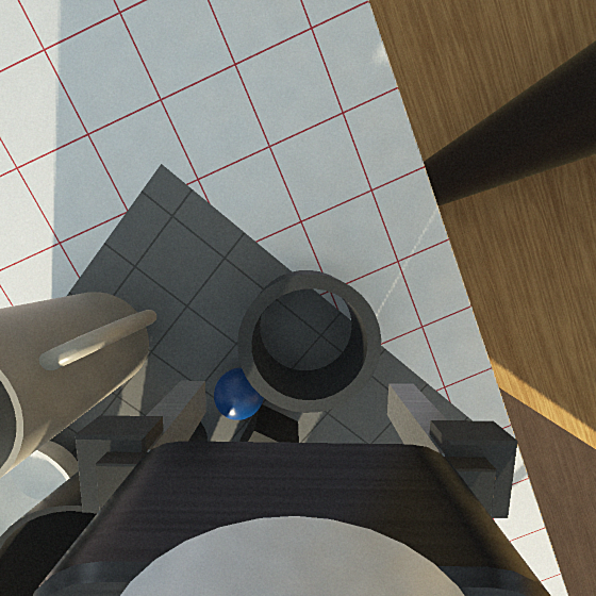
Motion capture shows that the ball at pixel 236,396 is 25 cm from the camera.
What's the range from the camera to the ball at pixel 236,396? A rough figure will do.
25 cm

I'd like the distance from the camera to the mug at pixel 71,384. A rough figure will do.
around 19 cm

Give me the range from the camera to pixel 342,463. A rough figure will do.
around 9 cm

